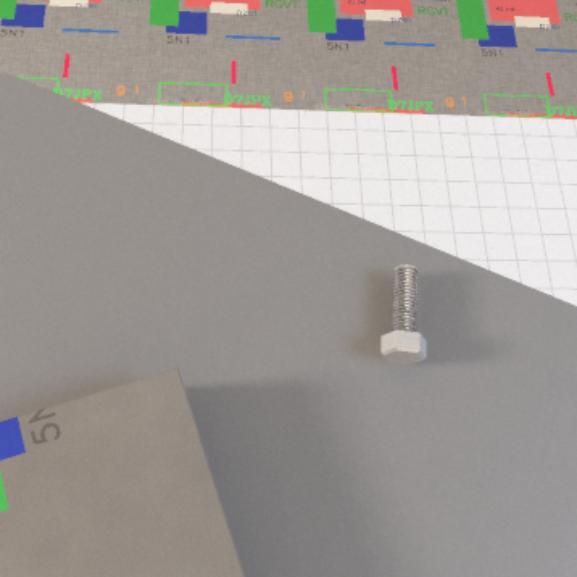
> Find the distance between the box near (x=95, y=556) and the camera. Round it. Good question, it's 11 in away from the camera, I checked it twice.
11 in
